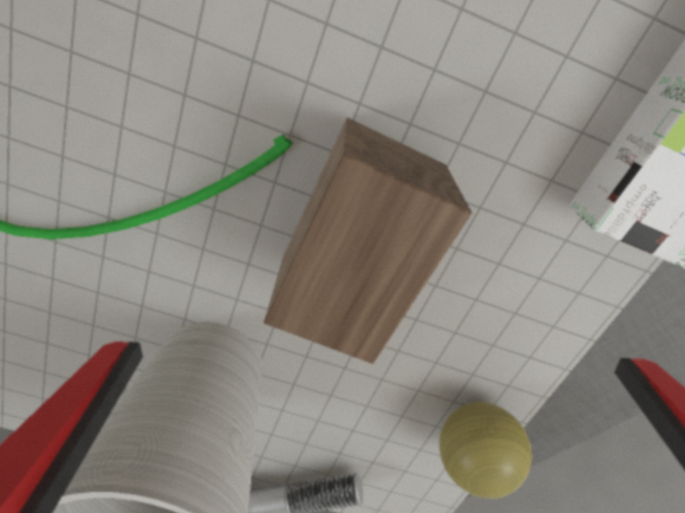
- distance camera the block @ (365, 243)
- 7 inches.
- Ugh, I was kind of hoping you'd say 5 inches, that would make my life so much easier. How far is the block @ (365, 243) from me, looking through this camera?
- 7 inches.
